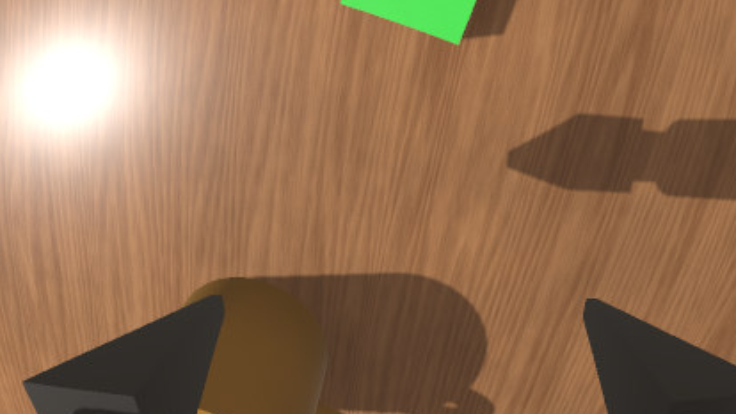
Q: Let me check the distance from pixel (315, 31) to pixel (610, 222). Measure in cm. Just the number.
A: 12.9
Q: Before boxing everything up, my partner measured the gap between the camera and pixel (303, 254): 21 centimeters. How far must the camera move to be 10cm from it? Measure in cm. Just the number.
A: 11
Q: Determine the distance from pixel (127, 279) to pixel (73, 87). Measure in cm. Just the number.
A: 8.4
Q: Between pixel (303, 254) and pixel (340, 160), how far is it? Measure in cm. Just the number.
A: 4.1
